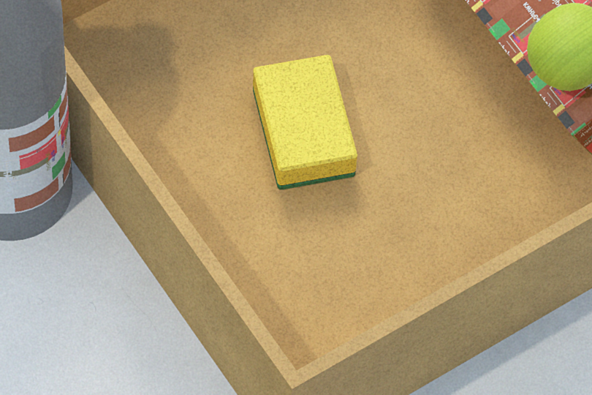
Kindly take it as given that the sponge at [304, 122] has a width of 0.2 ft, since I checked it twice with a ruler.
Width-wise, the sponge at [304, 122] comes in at 0.2 ft.
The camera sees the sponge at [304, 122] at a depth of 7.4 ft.
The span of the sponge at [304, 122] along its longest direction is 0.3 ft.
